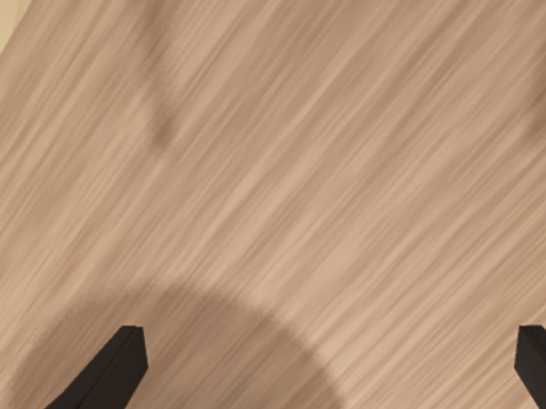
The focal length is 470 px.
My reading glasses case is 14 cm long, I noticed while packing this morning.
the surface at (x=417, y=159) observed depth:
16 cm.
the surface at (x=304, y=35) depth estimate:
15 cm.
